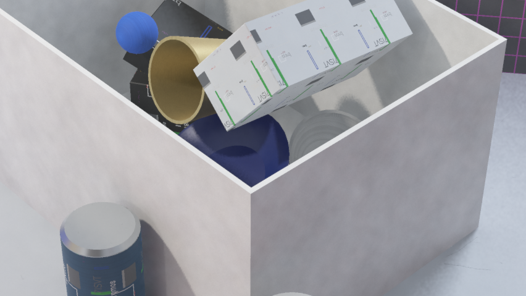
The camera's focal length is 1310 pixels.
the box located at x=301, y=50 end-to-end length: 18.8 cm
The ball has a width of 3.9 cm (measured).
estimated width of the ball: 3.9 cm
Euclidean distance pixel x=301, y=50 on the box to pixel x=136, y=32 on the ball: 19.9 cm
